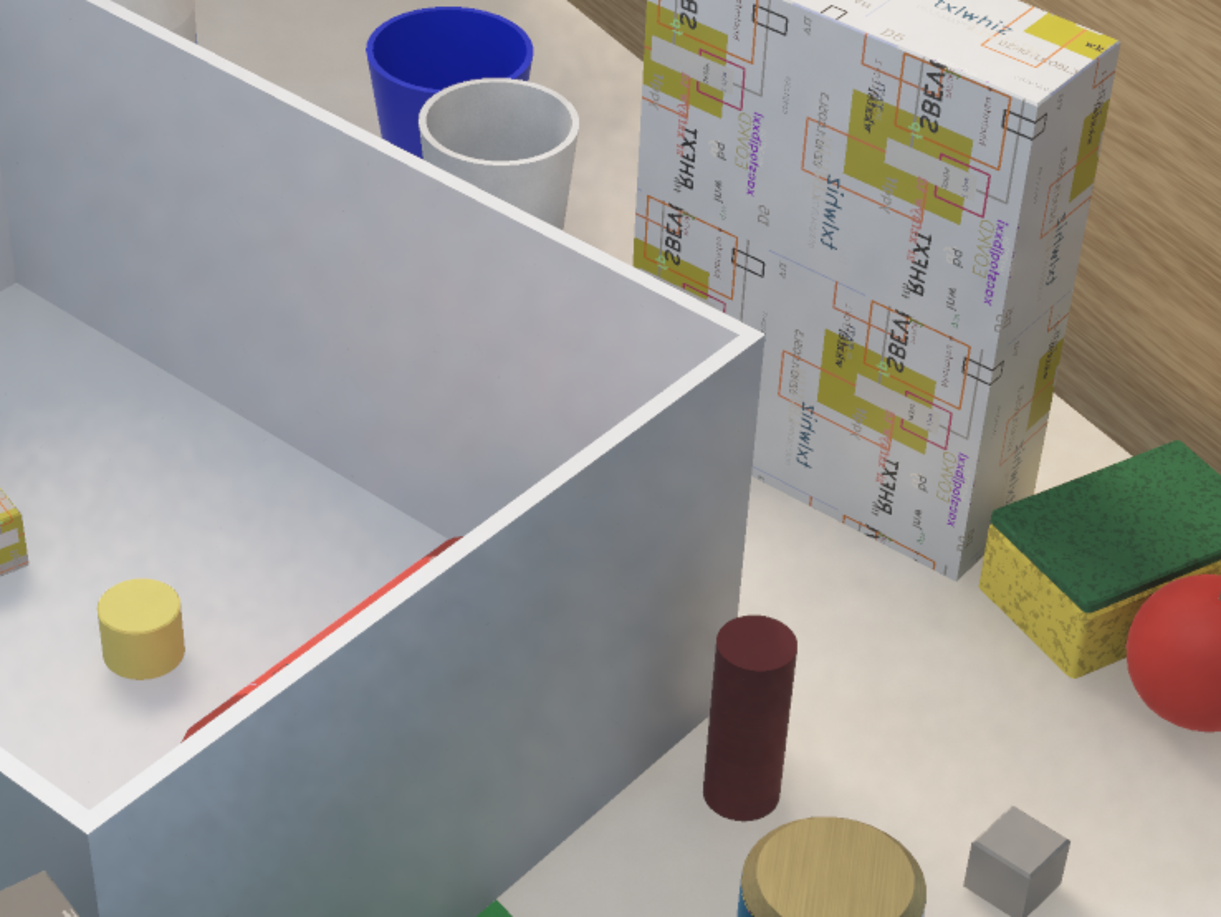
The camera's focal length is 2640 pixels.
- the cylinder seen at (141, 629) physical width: 3 centimetres
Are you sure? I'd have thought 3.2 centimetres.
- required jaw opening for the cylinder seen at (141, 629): 3 centimetres
